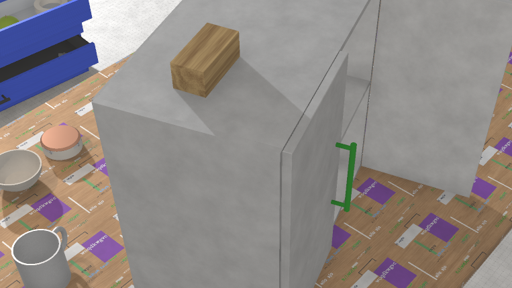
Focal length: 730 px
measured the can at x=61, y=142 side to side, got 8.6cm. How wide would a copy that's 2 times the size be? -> Going by the figure you gave, it's 17.2cm.
